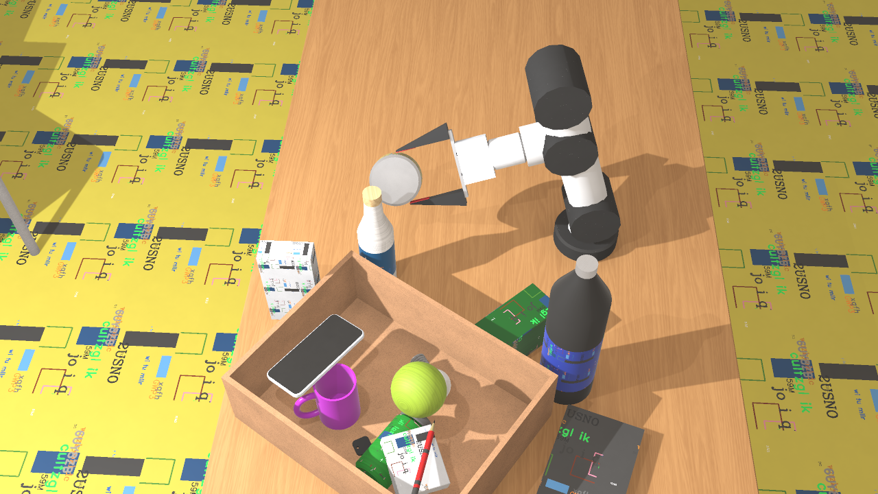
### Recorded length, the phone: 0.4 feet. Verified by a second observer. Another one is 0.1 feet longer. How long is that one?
That would be 0.5 feet.

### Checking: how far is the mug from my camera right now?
Depth: 4 feet.

